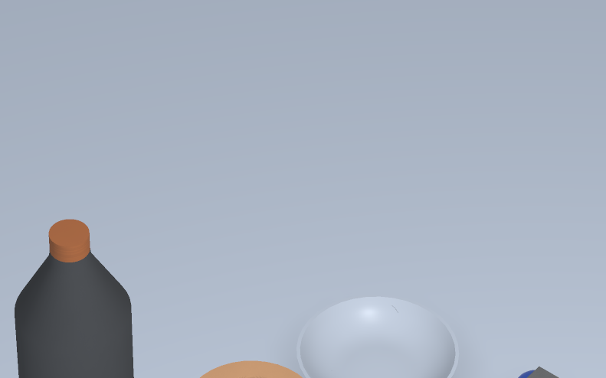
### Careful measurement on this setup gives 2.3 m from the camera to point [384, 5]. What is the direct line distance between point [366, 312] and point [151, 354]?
I get 0.13 m.

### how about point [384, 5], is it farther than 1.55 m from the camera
yes

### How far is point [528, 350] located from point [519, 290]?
I get 0.05 m.

